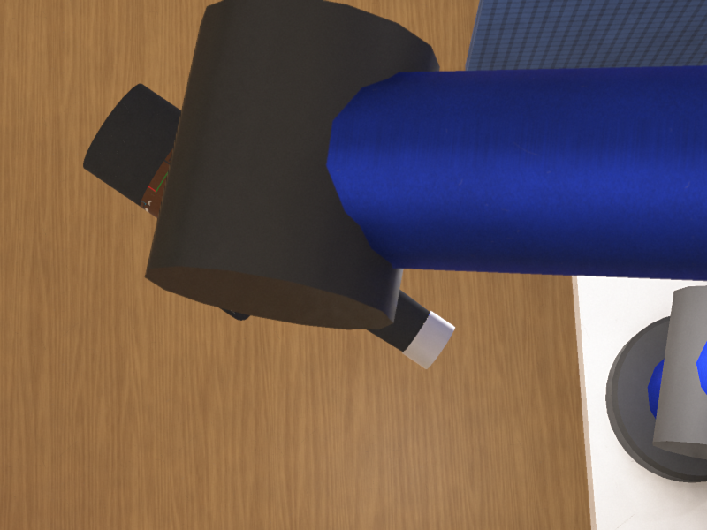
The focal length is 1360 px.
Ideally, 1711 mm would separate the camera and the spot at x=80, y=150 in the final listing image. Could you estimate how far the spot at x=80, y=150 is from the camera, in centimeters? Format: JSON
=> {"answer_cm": 194.7}
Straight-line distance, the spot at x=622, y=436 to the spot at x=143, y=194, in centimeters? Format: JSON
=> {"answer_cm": 49.1}
